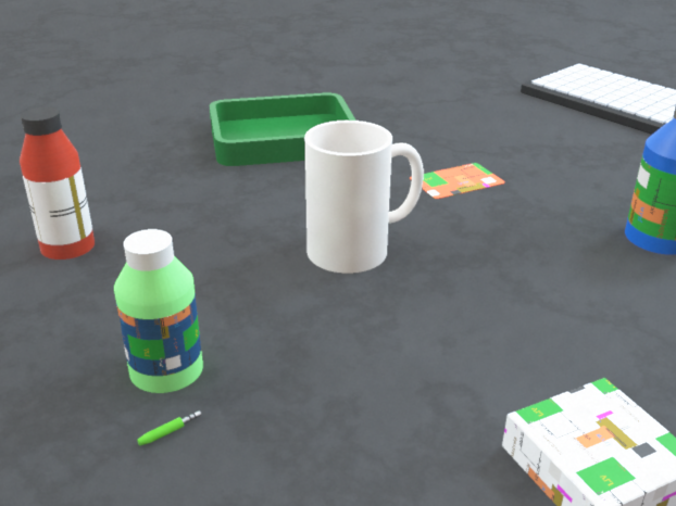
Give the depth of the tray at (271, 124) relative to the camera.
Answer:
~36.5 inches
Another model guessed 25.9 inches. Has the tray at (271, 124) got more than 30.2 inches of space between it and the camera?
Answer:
yes
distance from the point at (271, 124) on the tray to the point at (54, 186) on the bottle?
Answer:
~13.7 inches
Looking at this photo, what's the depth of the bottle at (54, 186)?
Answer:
~24.9 inches
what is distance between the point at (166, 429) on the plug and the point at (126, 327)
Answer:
~2.8 inches
